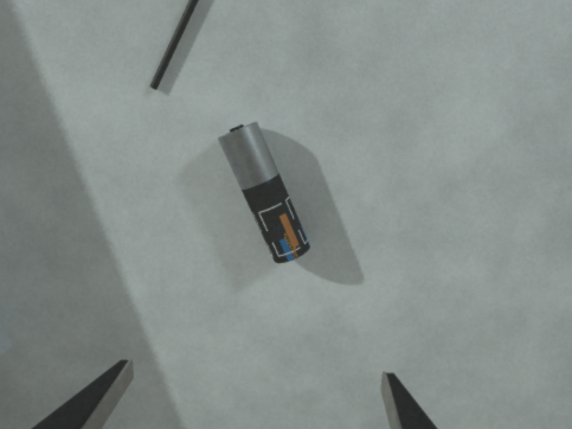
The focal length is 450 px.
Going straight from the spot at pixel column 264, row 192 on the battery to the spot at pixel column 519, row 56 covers 0.14 meters.
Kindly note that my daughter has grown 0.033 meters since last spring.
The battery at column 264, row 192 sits 0.22 meters from the camera.
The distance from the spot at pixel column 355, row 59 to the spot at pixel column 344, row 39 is 0.01 meters.
